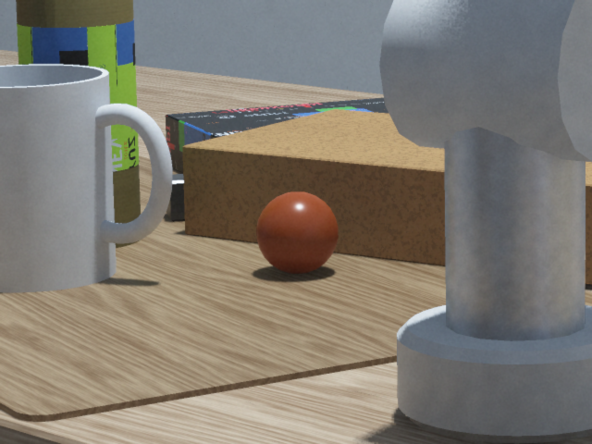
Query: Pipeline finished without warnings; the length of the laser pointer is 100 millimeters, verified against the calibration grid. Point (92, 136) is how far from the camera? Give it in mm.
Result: Looks like 1122 millimeters.
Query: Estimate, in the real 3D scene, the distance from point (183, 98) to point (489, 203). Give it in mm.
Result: approx 904 millimeters
